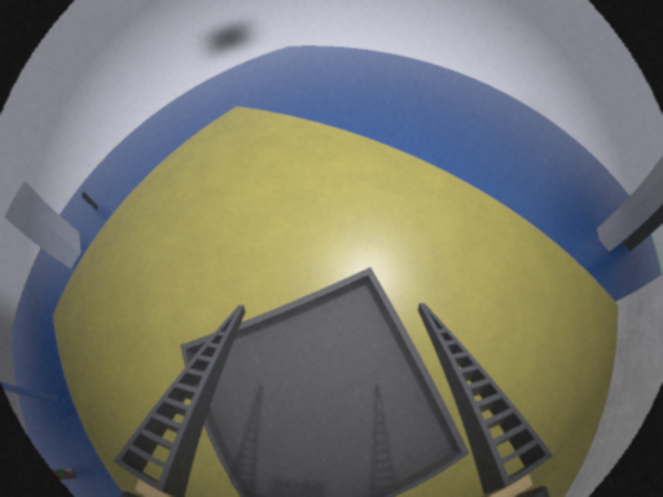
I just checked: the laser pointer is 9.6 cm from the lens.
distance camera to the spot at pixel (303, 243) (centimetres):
29.5
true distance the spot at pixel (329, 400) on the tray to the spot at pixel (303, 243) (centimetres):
19.7
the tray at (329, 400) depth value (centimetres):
19.8
